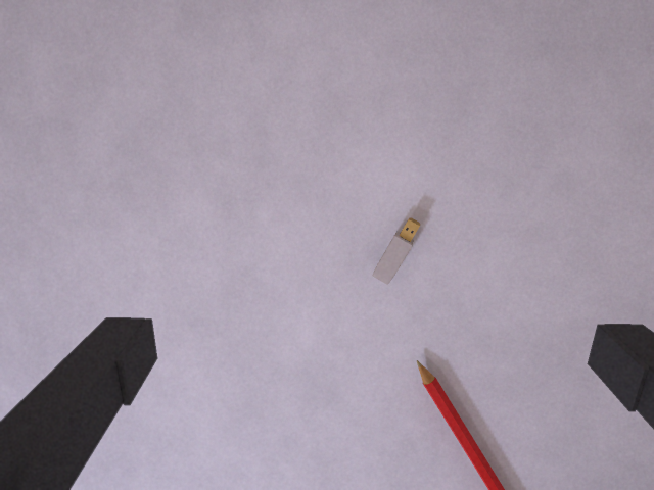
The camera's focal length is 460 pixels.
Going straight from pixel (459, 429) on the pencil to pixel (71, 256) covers 32.1 centimeters.
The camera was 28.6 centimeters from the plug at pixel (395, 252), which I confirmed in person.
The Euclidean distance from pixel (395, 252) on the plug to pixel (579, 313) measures 11.6 centimeters.
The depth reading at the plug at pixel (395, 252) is 28.6 centimeters.
